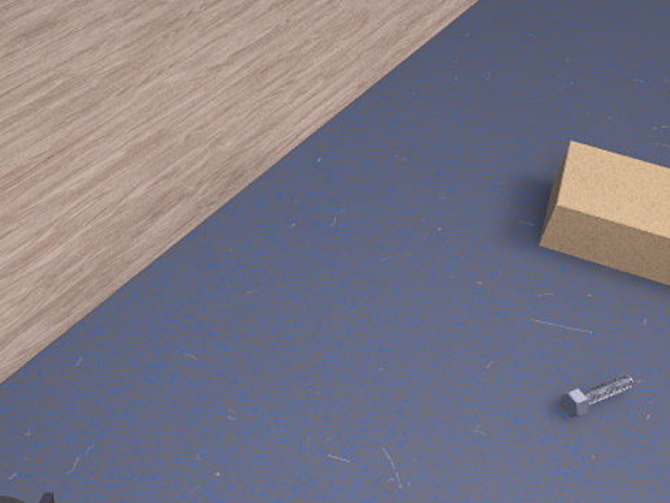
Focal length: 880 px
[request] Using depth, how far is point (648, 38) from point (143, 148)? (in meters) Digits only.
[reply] 0.979
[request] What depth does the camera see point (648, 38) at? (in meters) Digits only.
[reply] 0.776
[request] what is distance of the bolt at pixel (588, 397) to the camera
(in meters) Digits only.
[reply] 0.46
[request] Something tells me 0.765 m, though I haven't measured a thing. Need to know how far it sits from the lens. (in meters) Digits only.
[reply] 0.46
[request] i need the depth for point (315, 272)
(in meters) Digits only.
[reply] 0.51
